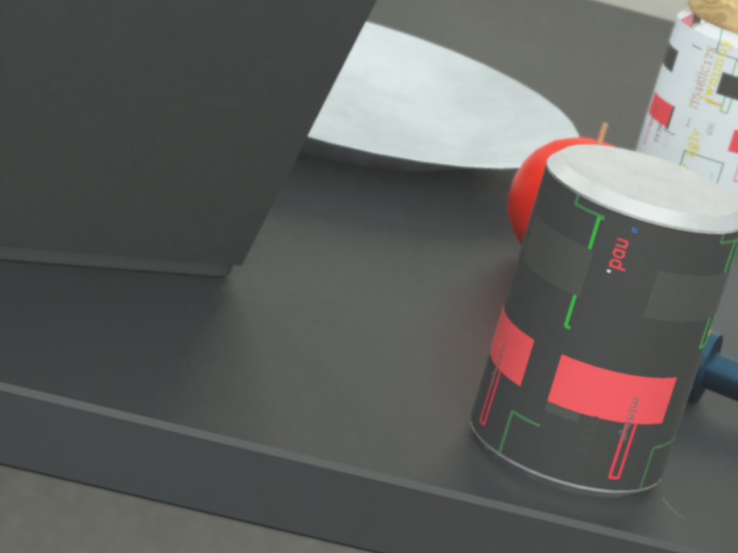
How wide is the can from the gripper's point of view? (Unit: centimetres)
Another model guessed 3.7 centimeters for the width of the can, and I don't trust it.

7.2

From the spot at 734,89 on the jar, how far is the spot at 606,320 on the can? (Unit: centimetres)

37.7

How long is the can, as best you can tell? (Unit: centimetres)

12.6

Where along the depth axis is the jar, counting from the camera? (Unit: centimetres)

114

